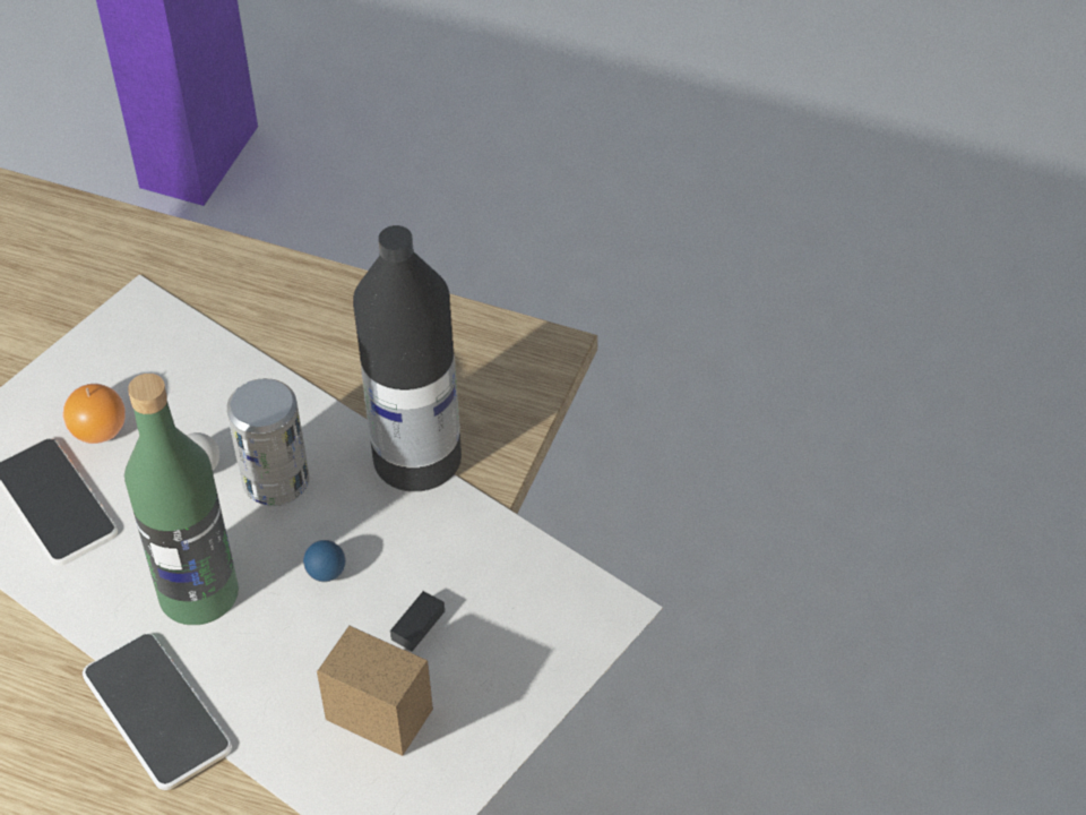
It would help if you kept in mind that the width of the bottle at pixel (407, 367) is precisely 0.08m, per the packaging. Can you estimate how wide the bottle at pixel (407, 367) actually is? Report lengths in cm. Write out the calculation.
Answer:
Actual size = 8.0 cm (from the question)
So the width is 8.0 cm.
